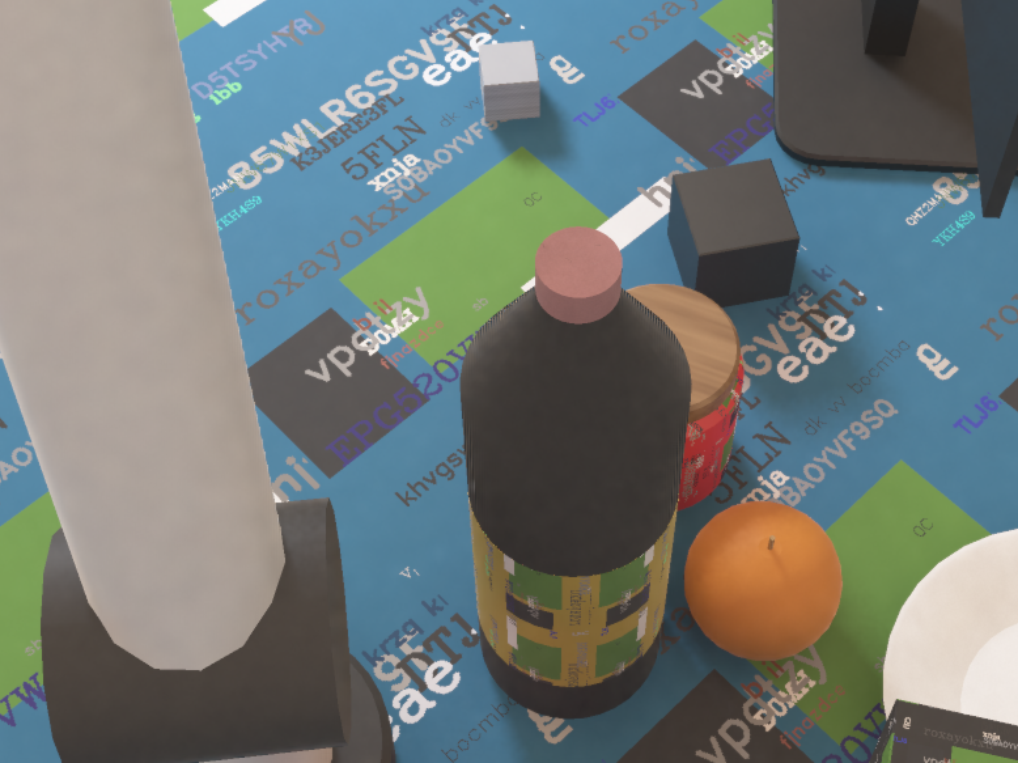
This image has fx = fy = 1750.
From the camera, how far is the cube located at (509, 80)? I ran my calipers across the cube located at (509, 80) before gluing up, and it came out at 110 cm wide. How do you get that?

110 cm can't be right, so I'll go by the picture.
Actual size ≈ 3.3 cm
Edge pixels: (480, 83), (538, 78)
Size in pixels = √((538 − 480)² + (83 − 78)²) = 58 px
Depth = focal length × actual size / size in pixels = 1750 × 3.3 / 58 = 99.6 cm
